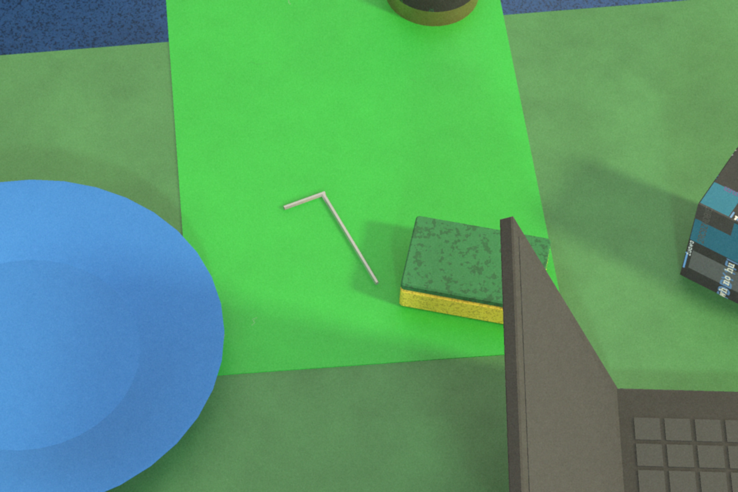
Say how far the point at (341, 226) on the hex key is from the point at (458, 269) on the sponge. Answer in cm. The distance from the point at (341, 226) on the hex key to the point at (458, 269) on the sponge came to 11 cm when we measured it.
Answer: 11 cm
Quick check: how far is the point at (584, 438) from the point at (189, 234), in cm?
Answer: 39 cm
